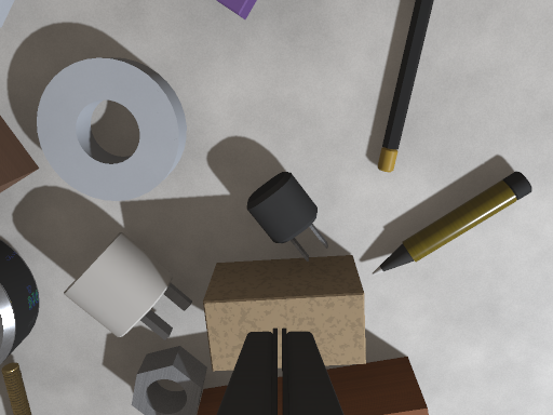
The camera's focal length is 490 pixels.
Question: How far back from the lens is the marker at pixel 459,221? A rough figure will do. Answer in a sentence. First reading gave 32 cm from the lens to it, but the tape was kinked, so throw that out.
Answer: Measured from the camera, the marker at pixel 459,221 is 26 cm away.

